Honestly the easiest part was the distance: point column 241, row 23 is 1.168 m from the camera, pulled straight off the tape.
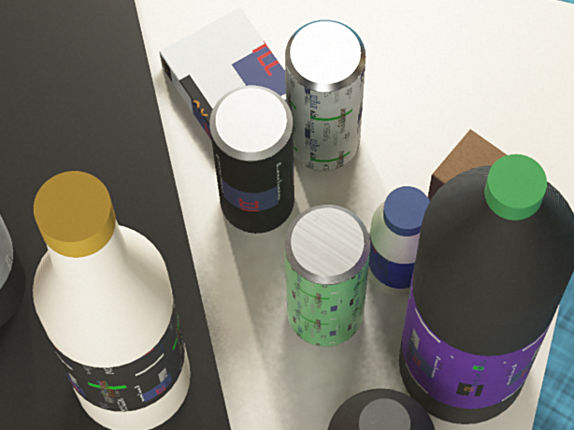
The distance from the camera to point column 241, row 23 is 1.168 m.
